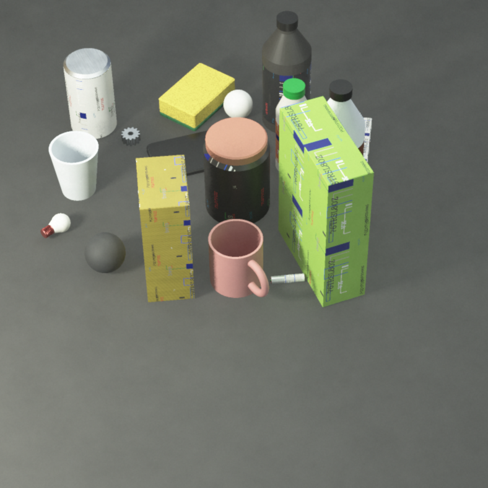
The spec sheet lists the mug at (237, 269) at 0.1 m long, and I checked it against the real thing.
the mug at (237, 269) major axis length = 0.1 m
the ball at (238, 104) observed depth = 2.06 m
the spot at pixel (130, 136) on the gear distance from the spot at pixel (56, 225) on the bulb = 0.2 m
